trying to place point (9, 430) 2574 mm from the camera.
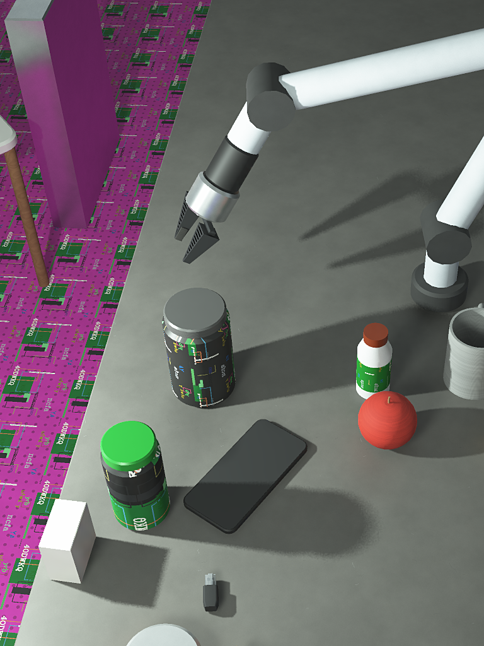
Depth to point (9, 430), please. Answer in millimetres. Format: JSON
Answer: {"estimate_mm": 2320}
